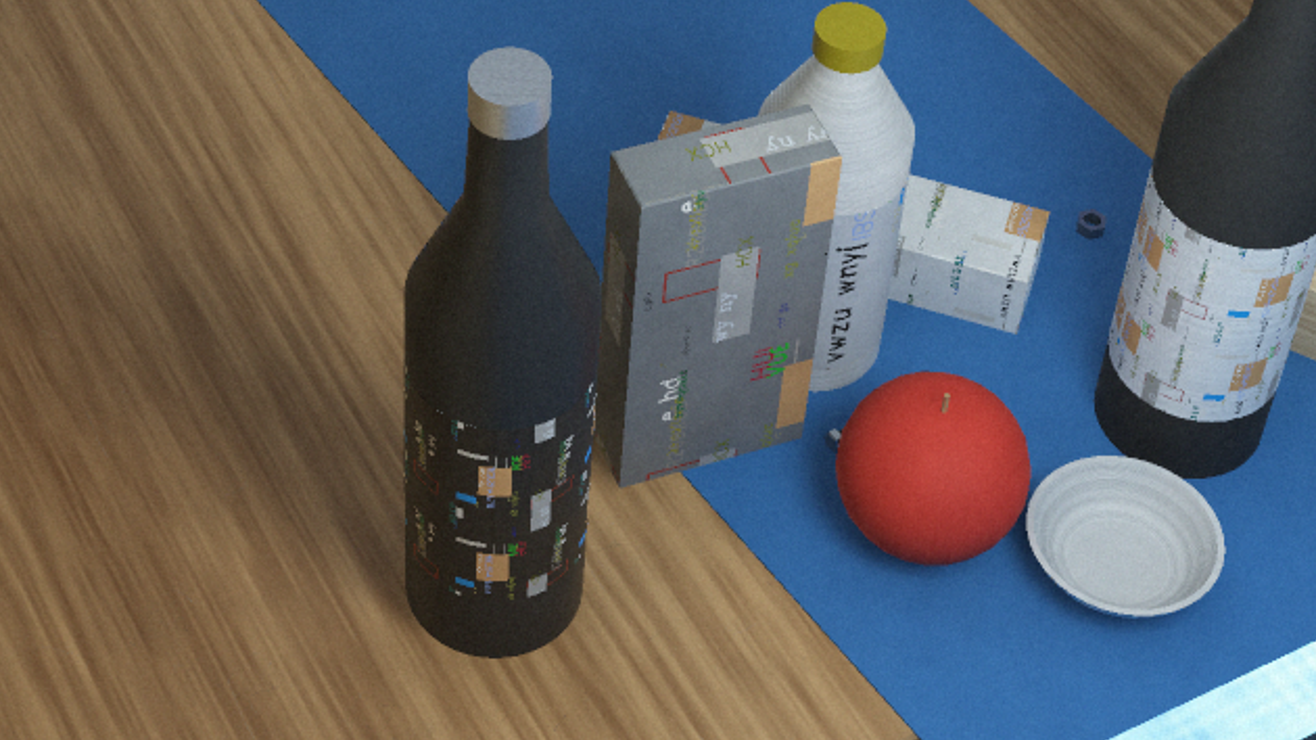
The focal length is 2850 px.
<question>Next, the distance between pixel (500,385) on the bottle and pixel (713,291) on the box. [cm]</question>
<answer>14.6</answer>
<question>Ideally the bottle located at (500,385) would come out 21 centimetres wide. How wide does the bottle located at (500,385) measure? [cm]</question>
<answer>7.3</answer>
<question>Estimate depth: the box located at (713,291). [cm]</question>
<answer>118.4</answer>
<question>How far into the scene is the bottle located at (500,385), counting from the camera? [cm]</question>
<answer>107</answer>
